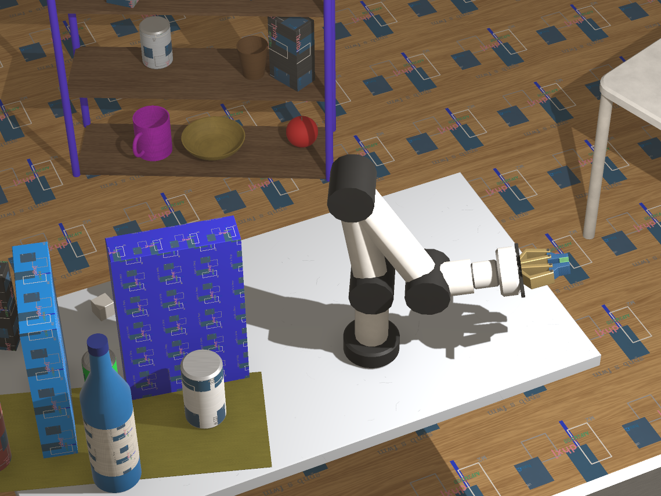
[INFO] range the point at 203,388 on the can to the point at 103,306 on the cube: 0.3 m.
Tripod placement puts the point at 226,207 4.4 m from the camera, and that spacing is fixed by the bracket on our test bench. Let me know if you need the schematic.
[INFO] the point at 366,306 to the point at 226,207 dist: 1.6 m.
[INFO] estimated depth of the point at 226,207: 4.4 m.
